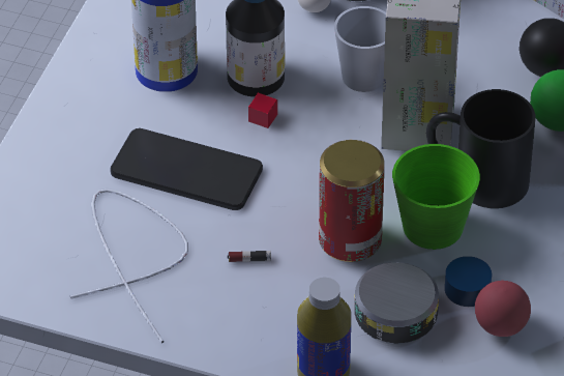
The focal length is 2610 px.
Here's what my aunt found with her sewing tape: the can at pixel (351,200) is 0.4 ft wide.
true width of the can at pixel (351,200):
0.4 ft
